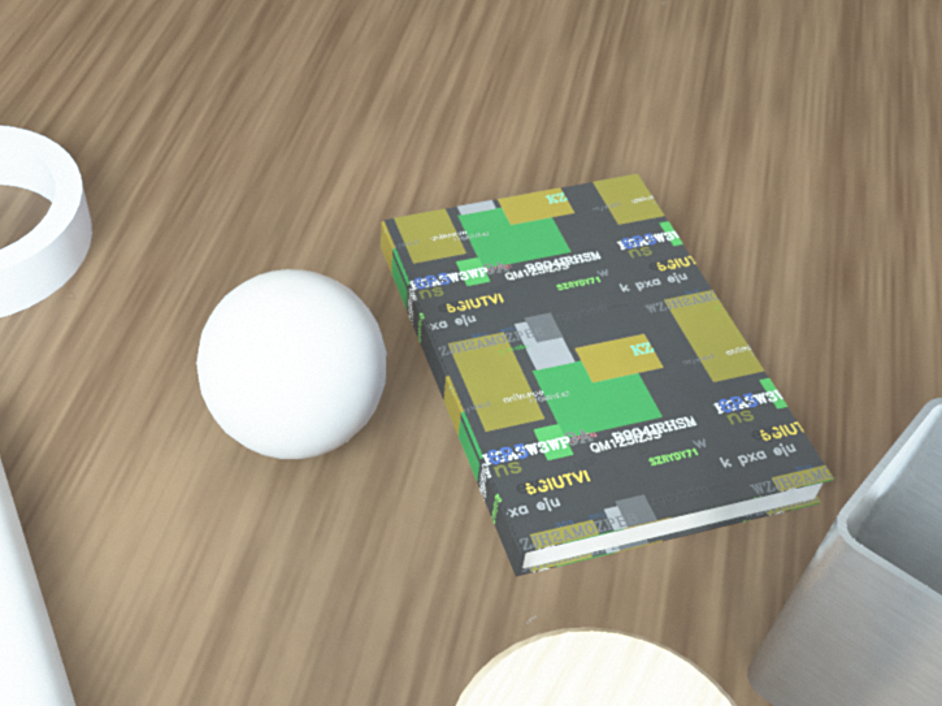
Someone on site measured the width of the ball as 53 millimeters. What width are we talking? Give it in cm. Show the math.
True size ≈ 5.3 cm (from the question)
Answer: 5.3 cm
